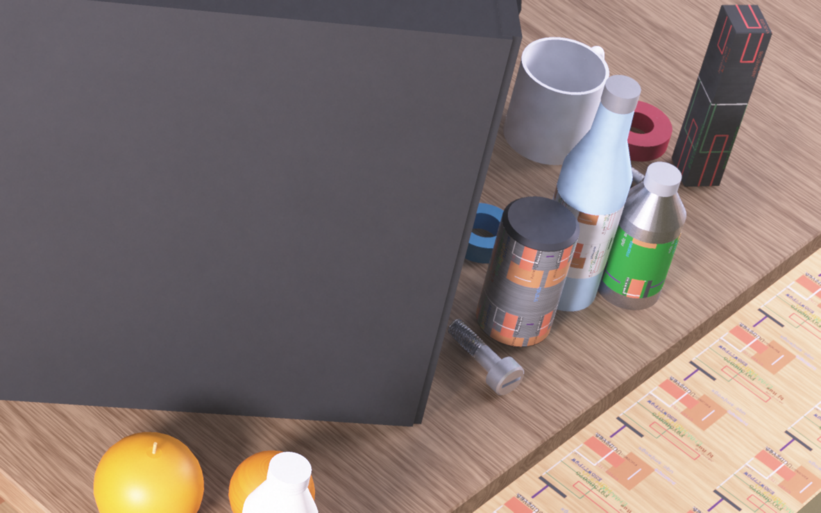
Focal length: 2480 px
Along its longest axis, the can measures 0.4 ft.
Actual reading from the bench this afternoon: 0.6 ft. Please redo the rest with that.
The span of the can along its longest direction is 0.6 ft.
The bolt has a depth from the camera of 9.3 ft.
